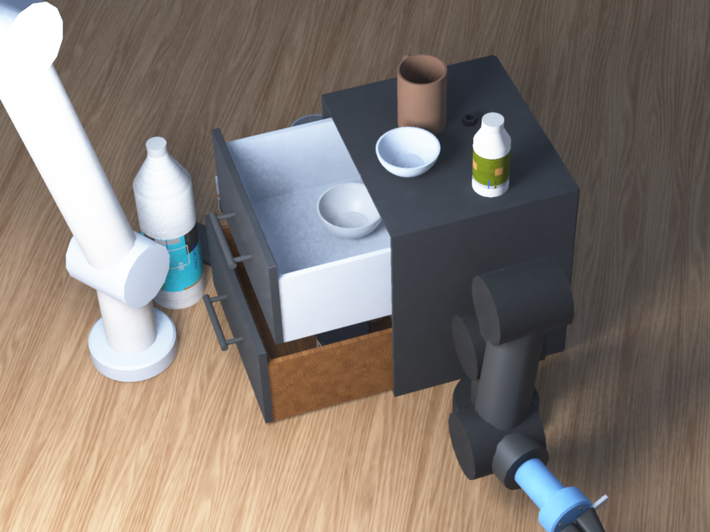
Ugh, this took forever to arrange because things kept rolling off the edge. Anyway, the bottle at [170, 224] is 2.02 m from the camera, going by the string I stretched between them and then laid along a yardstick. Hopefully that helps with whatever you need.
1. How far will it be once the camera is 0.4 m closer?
That would be 1.62 m.
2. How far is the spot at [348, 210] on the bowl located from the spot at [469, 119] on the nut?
0.2 m
